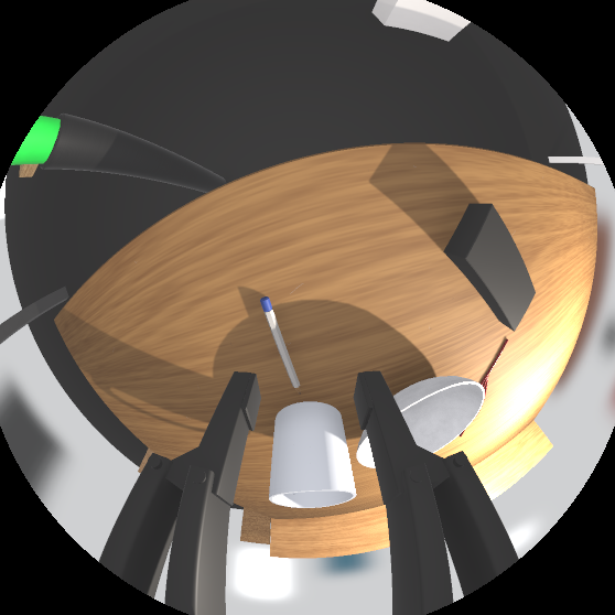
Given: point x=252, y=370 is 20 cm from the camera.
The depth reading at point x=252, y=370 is 20 cm.
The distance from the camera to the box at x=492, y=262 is 13 cm.
